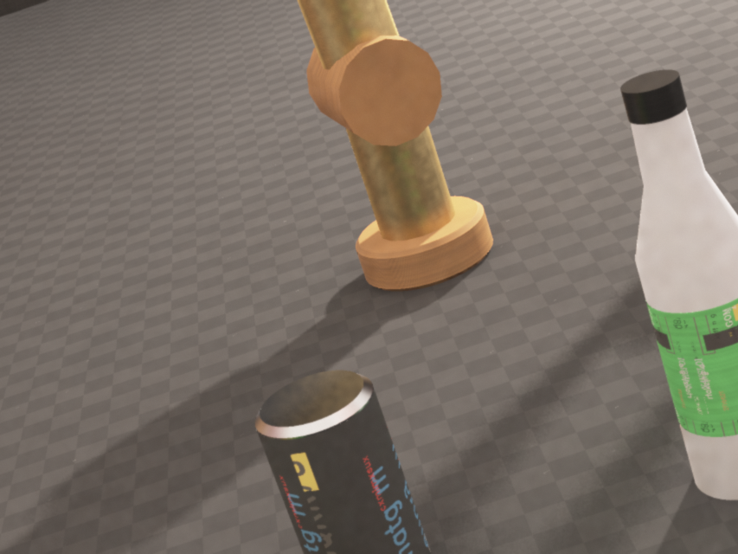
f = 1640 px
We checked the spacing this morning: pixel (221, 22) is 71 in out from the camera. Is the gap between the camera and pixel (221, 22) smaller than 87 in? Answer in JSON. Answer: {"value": true}
